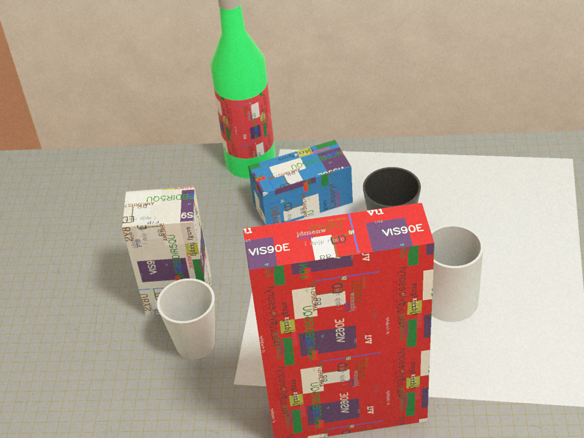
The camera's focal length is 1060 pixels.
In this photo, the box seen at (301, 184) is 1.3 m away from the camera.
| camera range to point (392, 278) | 0.947 m. |
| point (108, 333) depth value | 1.236 m. |
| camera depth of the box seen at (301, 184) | 1.3 m. |
